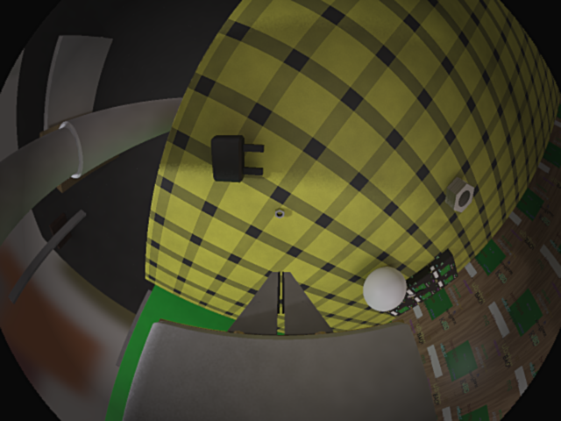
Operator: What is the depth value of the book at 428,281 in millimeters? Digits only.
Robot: 257
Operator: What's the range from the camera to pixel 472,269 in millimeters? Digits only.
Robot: 386
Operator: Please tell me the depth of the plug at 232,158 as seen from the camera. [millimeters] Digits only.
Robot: 155
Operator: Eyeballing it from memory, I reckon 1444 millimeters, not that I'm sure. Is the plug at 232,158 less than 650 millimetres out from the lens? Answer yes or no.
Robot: Yes
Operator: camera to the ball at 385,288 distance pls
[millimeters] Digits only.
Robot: 206
